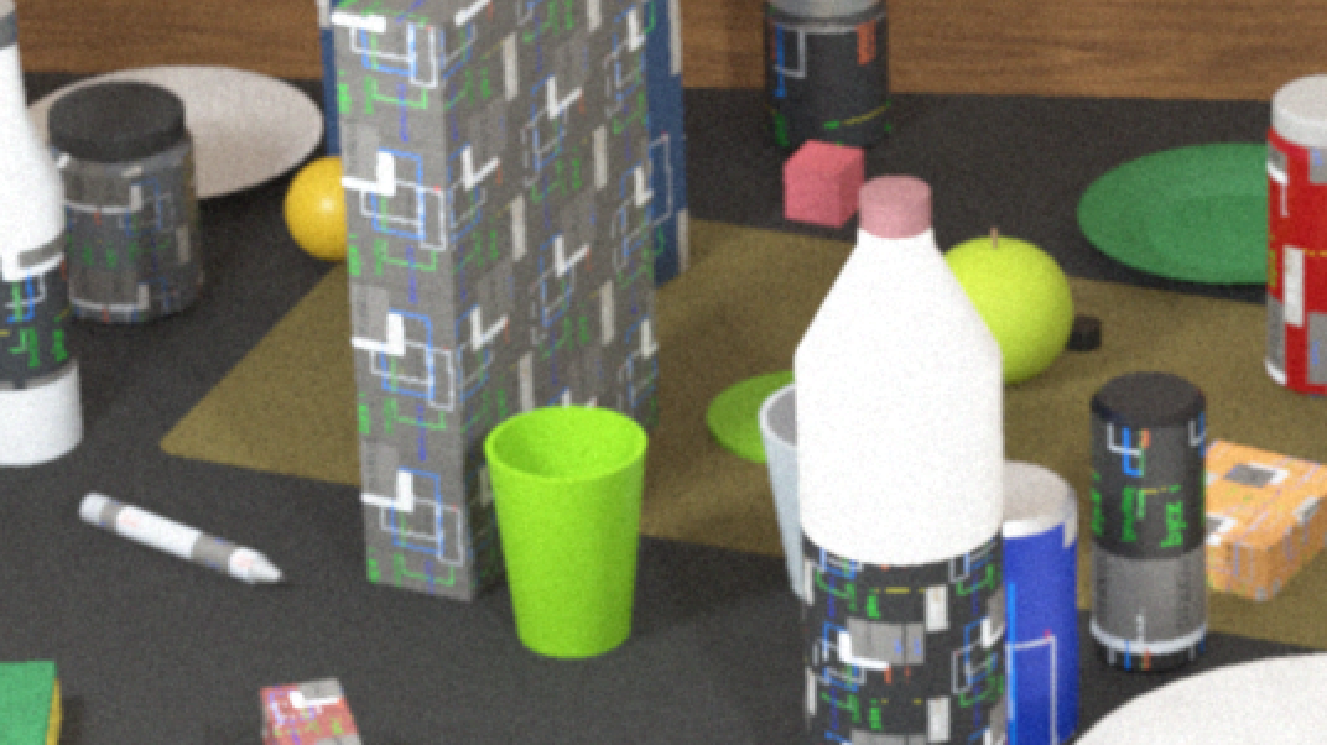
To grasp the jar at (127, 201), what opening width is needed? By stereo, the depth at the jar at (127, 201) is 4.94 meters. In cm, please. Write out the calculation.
Depth ≈ 494.0 cm (as stated)
Edges: (66, 212), (196, 191)
Size in the image = √((196 − 66)² + (212 − 191)²) = 132 px
Focal length ≈ 7340 px
True size = depth × size in the image / focal length = 494.0 × 132 / 7340 = 8.9 cm
